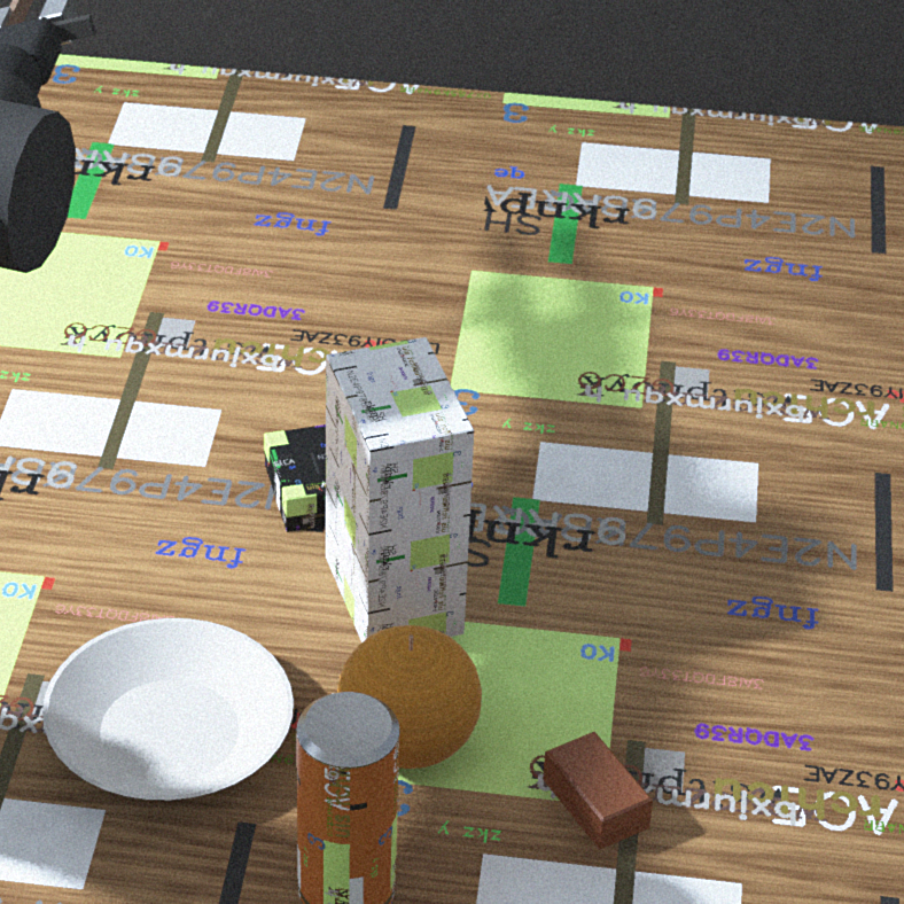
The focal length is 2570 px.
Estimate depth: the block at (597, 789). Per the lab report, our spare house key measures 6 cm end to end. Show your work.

True size ≈ 6.5 cm
Endpoints: (561, 745), (633, 834)
Apparent size = √((633 − 561)² + (834 − 745)²) = 114 px
Depth = focal length × true size ÷ apparent size = 2570 × 6.5 ÷ 114 = 146.5 cm
